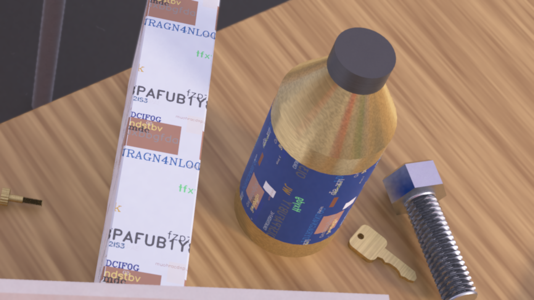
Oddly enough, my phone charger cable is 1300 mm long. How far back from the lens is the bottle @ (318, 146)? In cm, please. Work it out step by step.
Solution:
True size ≈ 6.0 cm
Edges: (269, 111), (373, 170)
Size in the image = √((373 - 269)² + (170 - 111)²) = 120 px
Focal length ≈ 1110 px
Depth = focal length × true size / size in the image = 1110 × 6.0 / 120 = 55.5 cm
